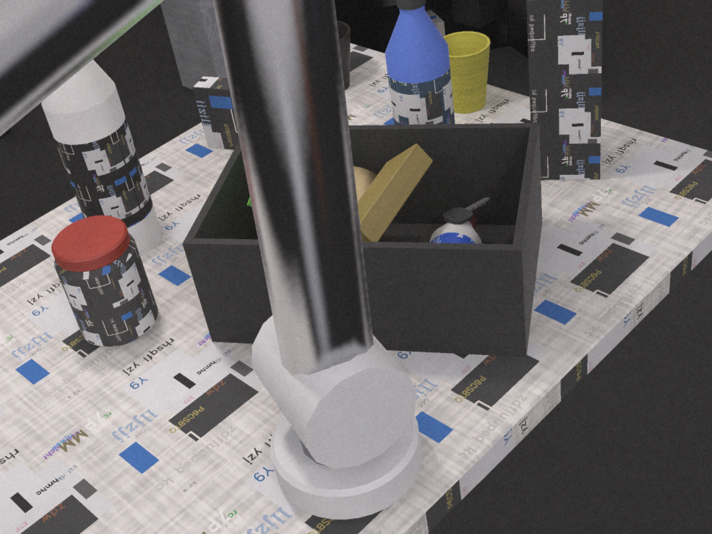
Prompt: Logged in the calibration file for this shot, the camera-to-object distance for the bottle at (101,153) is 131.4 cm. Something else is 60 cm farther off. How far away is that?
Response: 191.4 cm

